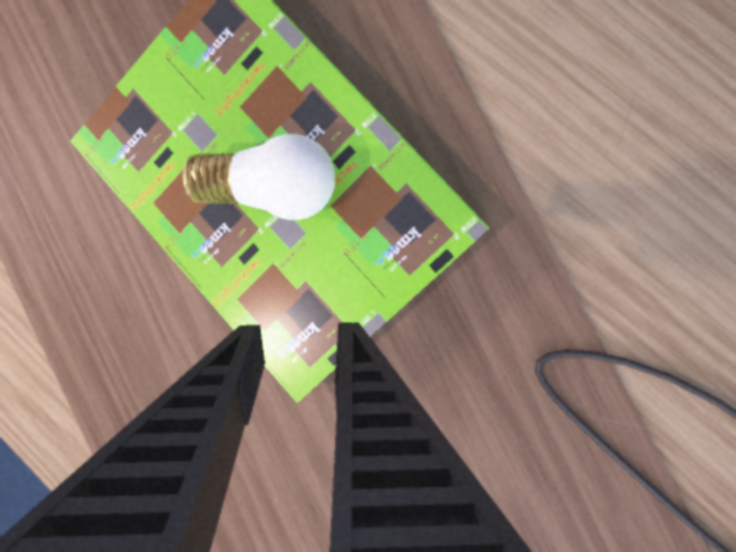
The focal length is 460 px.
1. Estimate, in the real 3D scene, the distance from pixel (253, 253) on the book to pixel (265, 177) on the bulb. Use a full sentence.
A string stretched from pixel (253, 253) on the book to pixel (265, 177) on the bulb would measure 6 cm.
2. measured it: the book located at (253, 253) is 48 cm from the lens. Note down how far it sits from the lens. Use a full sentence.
In camera coordinates, the book located at (253, 253) has a depth of 48 cm.
